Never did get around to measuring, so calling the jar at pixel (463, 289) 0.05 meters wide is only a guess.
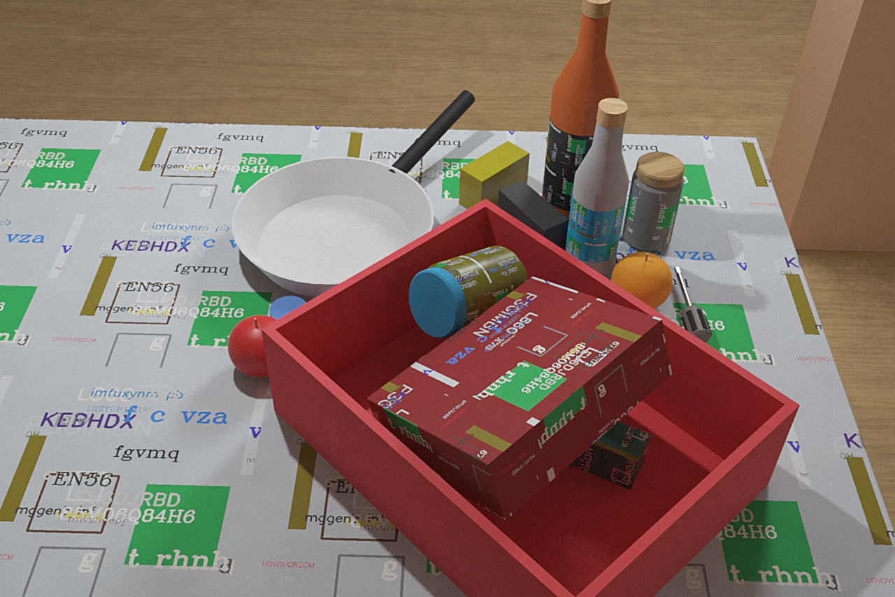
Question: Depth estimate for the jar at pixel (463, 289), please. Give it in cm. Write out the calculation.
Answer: Actual size ≈ 6.3 cm
Endpoints: (445, 260), (483, 312)
Apparent size = √((483 - 445)² + (312 - 260)²) = 64 px
Focal length ≈ 1000 px
Depth = focal length · actual size / apparent size = 1000 · 6.3 / 64 = 98.4 cm
